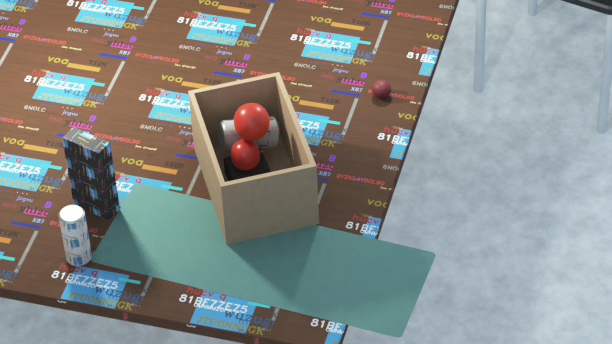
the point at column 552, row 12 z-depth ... 5.79 metres
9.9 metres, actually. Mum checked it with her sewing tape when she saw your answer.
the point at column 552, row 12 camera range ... 9.9 metres
